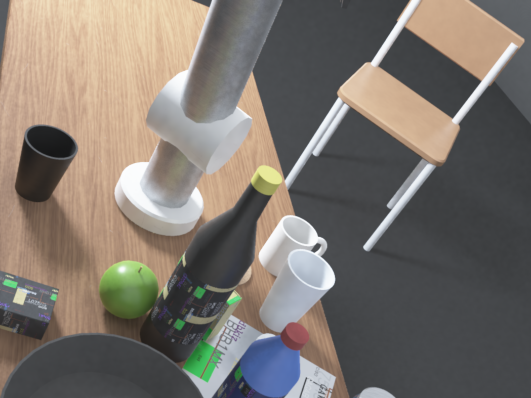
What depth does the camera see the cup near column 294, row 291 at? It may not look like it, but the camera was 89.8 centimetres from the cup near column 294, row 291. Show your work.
Depth = 89.8 cm (from the question)
Answer: 89.8 cm
